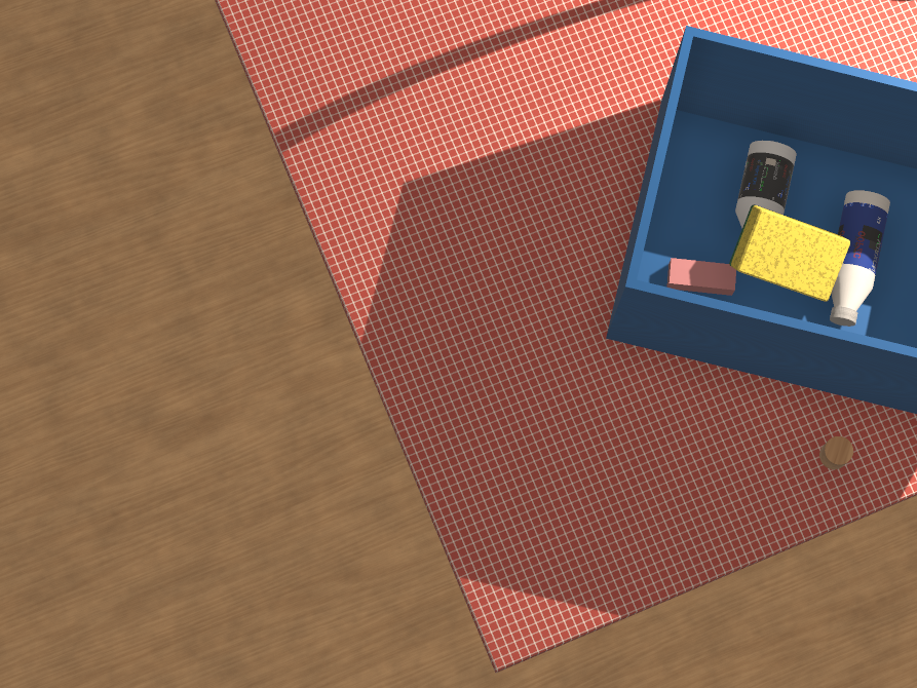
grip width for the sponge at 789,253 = 7 cm.
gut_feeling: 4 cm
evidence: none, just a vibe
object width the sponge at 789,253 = 7 cm.
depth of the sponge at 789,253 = 231 cm.
